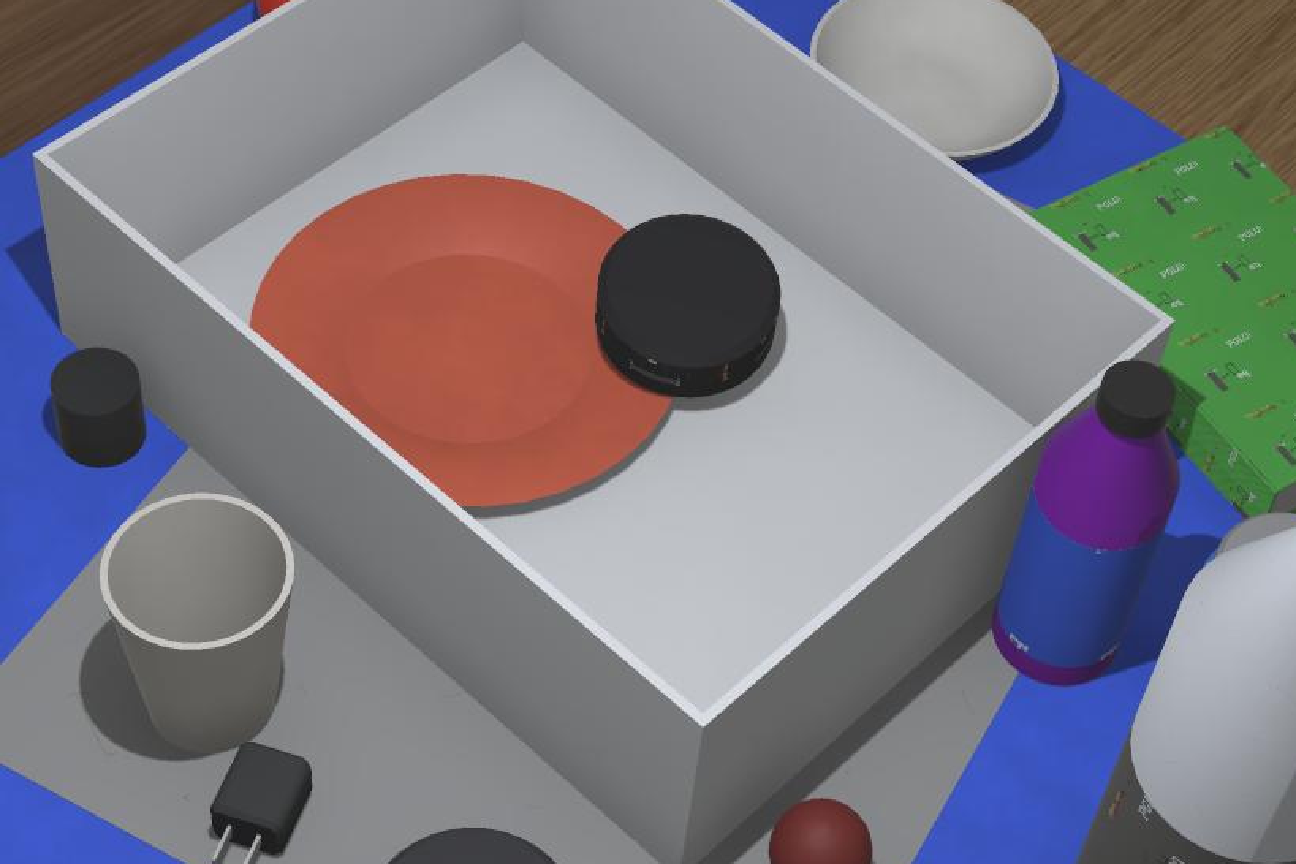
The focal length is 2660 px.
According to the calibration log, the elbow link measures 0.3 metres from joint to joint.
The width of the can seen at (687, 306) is 0.08 metres.
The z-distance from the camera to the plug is 1.08 metres.
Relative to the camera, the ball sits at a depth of 1.07 metres.
